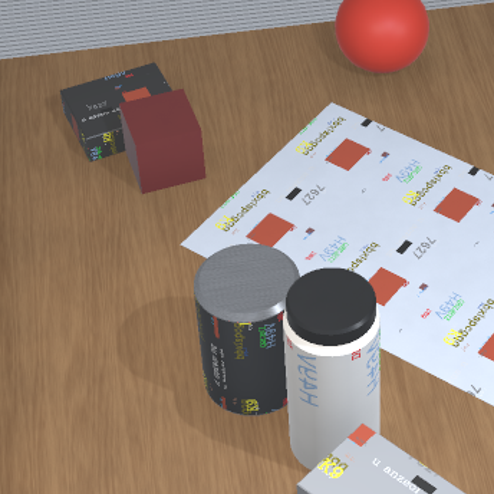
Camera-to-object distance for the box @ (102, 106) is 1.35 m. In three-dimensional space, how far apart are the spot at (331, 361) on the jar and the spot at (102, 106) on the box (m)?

~0.423 m

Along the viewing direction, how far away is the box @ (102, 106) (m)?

1.35 m

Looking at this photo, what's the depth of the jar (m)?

~1.022 m

